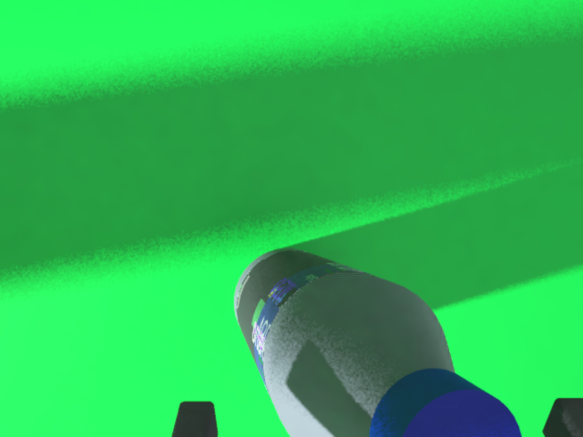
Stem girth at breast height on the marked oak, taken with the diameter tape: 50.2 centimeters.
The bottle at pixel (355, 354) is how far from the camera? 11.8 centimeters
